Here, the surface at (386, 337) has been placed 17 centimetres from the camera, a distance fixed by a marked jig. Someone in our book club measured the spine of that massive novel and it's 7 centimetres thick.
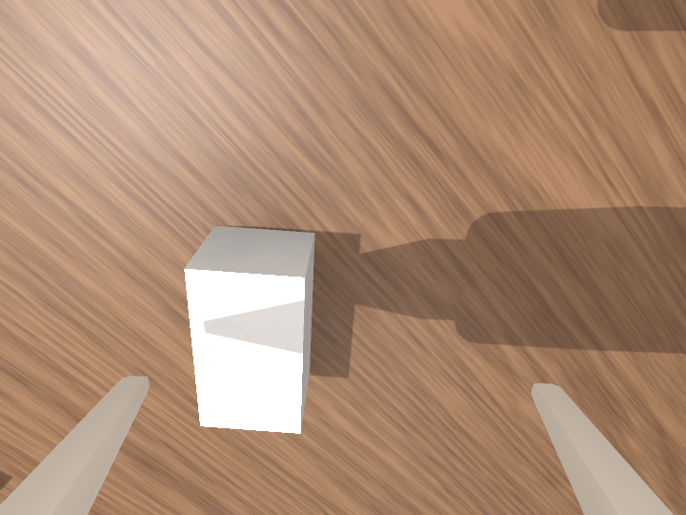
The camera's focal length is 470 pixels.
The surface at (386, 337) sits 17 centimetres from the camera.
